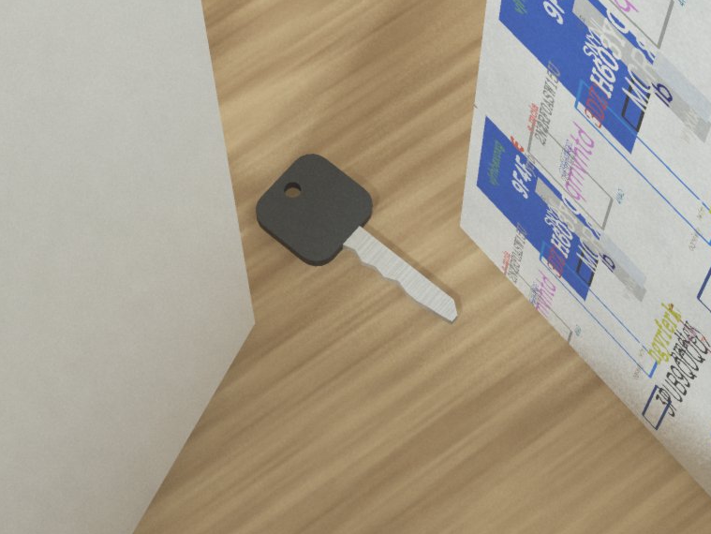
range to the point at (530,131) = 35.5 centimeters
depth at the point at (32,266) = 26.7 centimeters
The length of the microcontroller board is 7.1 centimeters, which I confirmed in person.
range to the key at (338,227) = 42.6 centimeters
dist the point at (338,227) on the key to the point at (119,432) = 9.4 centimeters
